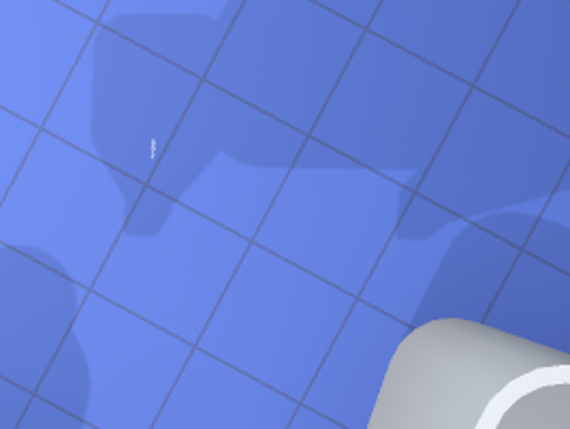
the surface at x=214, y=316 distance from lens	8 inches
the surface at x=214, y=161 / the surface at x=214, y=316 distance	2 inches
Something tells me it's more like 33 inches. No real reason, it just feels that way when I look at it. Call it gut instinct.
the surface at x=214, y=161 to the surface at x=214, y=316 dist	2 inches
